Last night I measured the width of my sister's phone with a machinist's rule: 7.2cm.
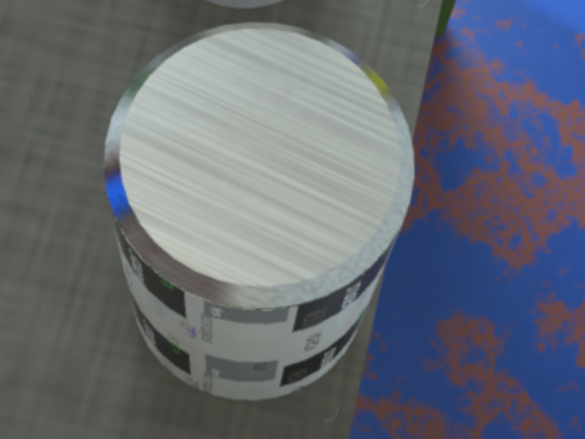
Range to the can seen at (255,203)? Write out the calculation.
Actual size ~ 7.1 cm
Edges: (105, 146), (383, 264)
Apparent size = sqrt((383 - 105)**2 + (264 - 146)**2) = 302 px
Focal length ~ 1210 px
Distance from the camera = focal length * actual size / apparent size = 1210 * 7.1 / 302 = 28.4 cm
